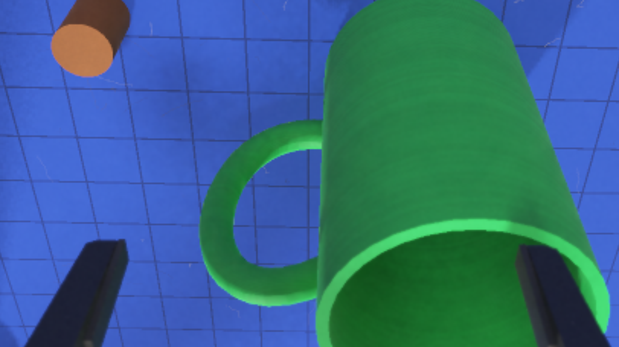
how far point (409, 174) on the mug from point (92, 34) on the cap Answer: ~4.6 inches
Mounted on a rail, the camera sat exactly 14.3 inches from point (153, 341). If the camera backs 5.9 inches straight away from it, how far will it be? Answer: 20.2 inches
